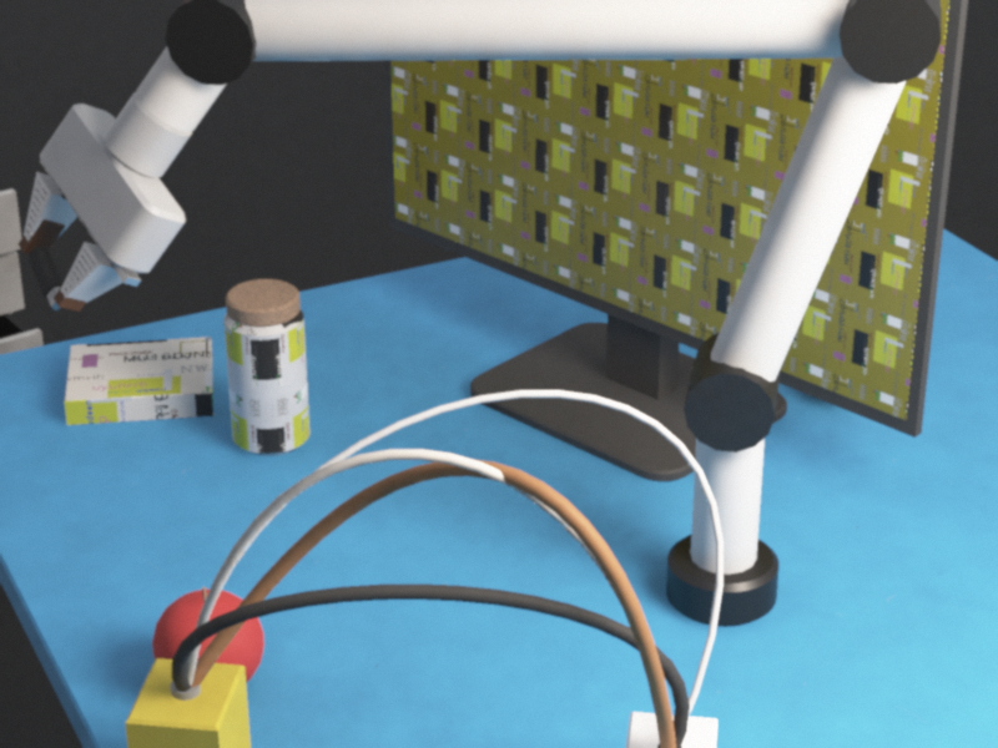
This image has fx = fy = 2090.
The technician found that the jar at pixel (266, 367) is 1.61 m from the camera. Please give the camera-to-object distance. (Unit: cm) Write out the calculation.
Depth ≈ 161.0 cm (your figure)
There's nothing to calculate: the depth is 161.0 cm.
